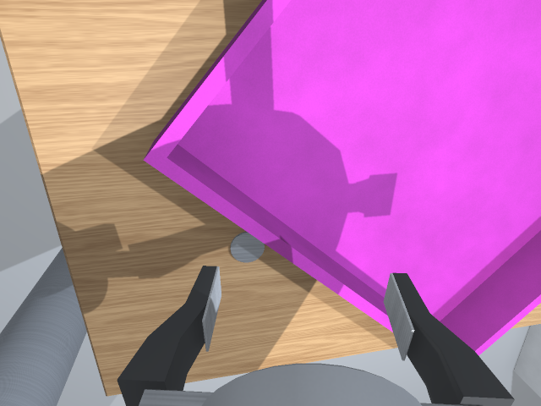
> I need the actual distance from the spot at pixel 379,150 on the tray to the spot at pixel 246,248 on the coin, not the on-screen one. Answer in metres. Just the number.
0.106
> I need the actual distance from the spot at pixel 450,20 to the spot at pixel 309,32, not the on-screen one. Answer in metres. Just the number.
0.081
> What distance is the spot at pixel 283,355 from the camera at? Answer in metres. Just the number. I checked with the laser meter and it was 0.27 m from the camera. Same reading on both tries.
0.27
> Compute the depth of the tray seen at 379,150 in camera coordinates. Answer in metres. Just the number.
0.213
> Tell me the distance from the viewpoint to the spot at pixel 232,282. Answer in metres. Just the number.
0.234
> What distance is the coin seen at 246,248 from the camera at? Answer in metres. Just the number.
0.224
